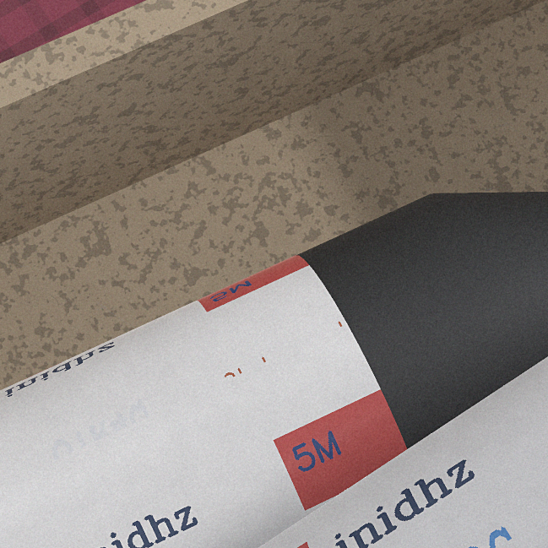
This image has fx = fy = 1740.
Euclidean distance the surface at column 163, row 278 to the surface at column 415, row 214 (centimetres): 9.1
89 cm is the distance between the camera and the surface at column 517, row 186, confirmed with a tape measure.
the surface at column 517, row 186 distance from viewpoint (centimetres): 89
